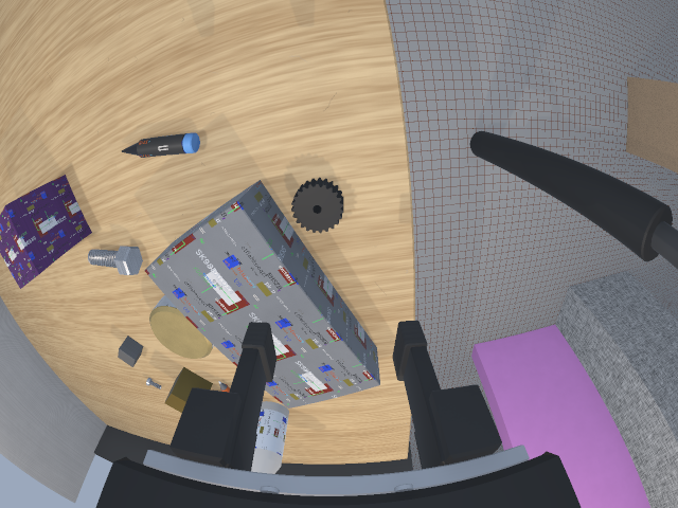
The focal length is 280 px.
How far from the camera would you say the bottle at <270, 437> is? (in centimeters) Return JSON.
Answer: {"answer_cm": 34.3}
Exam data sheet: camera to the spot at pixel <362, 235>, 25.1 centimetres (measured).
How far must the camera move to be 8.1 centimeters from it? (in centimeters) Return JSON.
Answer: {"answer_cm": 17}
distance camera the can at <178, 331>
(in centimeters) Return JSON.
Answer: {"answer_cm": 27.6}
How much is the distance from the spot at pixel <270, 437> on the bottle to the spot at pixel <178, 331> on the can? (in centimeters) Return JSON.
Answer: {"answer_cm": 20.9}
